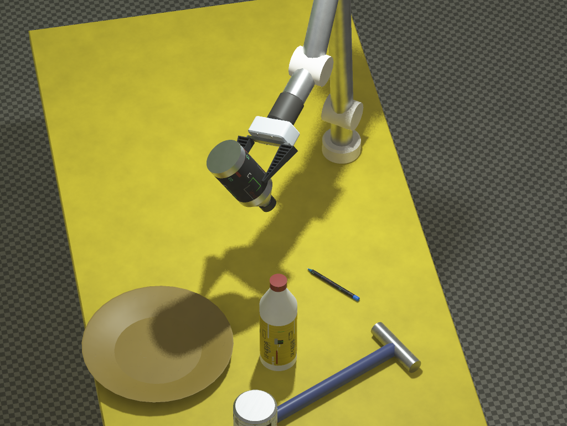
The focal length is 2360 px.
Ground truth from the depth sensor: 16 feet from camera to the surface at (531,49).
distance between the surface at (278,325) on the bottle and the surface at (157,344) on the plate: 0.7 feet
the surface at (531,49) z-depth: 16 feet
